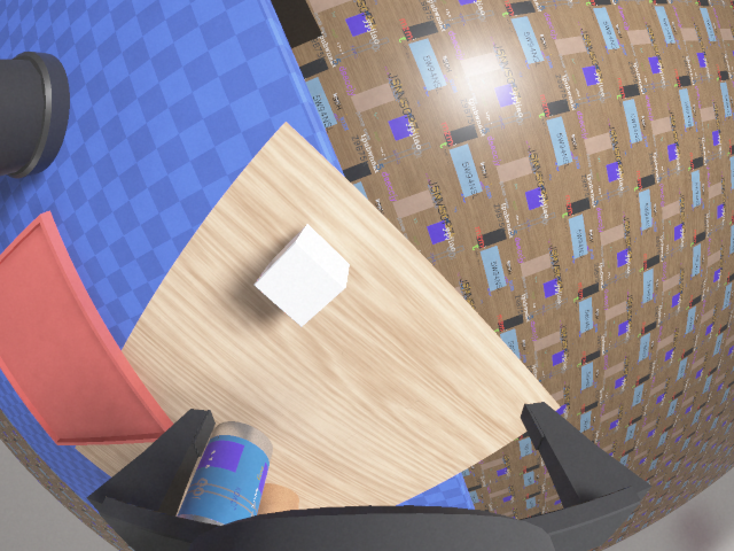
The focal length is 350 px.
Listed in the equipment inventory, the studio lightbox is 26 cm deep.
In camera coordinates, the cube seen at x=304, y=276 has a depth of 16 cm.
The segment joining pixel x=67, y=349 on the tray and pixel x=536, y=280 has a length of 134.5 cm.
